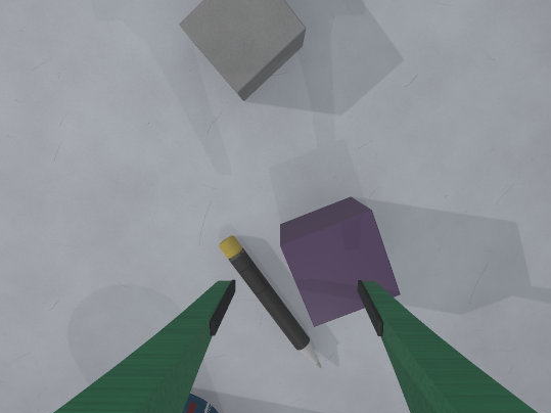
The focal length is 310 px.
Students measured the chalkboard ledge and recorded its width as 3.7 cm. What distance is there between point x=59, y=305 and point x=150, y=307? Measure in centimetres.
5.6 cm.
